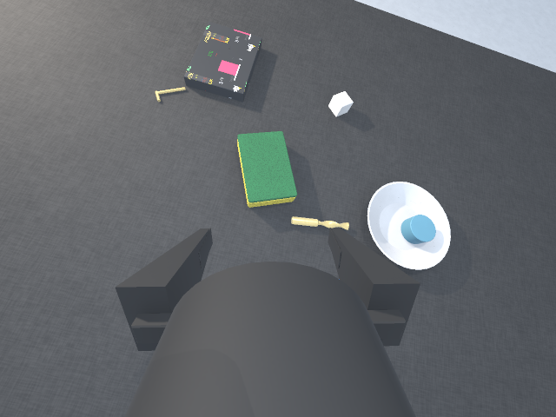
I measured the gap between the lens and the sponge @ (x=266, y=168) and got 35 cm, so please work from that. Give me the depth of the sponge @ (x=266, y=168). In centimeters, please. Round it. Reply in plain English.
In camera coordinates, the sponge @ (x=266, y=168) has a depth of 35 cm.

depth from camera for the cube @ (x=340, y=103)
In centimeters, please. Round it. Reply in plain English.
The depth at the cube @ (x=340, y=103) is 41 cm.

